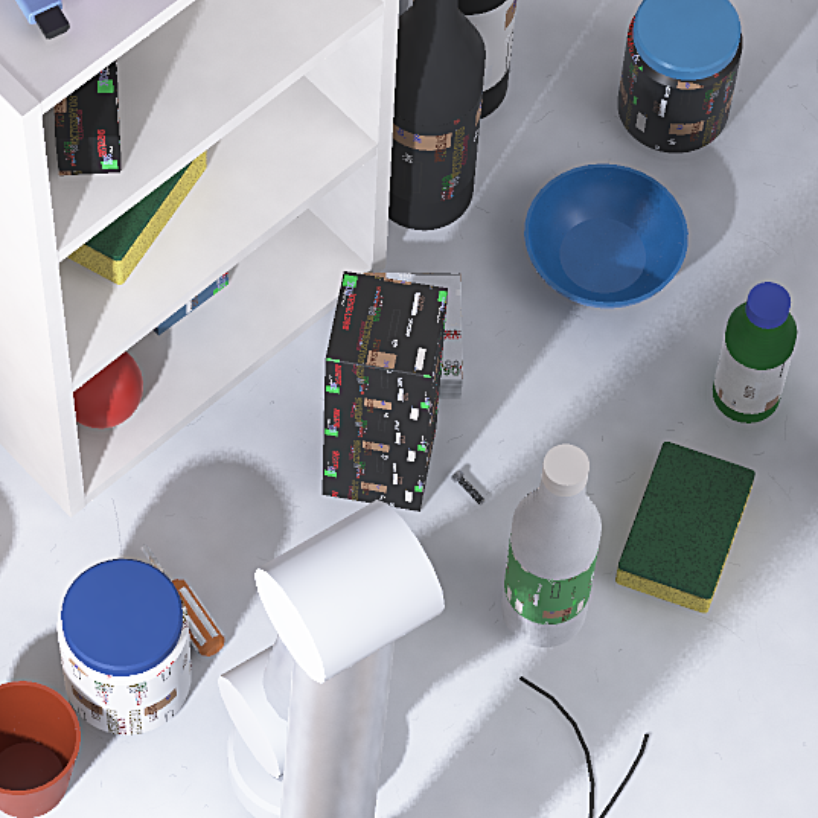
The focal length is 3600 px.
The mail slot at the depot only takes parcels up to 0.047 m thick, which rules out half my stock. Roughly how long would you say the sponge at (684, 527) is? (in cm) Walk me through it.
Depth ~ 254.7 cm
Endpoints: (659, 598), (709, 456)
Apparent size = sqrt((709 - 659)**2 + (598 - 456)**2) = 151 px
Physical size = depth * apparent size / focal length = 254.7 * 151 / 3600 = 10.7 cm
